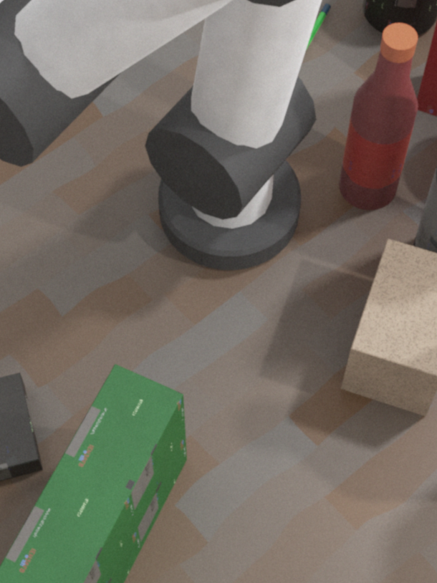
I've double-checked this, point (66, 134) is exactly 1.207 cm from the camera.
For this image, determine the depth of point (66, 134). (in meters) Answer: 1.207 cm can't be right. It looks like about 1.207 m.
